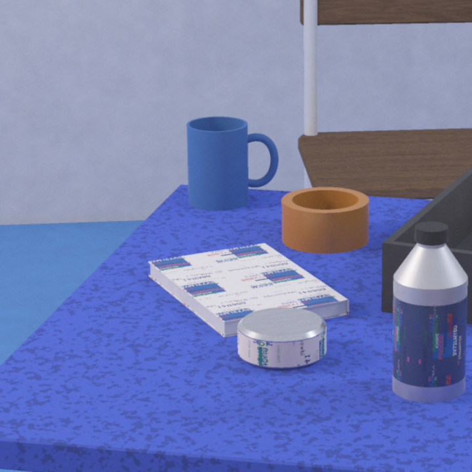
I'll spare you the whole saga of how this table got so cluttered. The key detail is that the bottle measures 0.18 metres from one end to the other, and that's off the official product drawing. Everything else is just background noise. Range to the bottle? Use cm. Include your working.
True span ≈ 18.0 cm, as given
Endpoints: (428, 402), (431, 222)
Span in the image = √((431 − 428)² + (402 − 222)²) = 180 px
Focal length ≈ 1860 px
Distance from the camera = focal length × true span / span in the image = 1860 × 18.0 / 180 = 186.0 cm
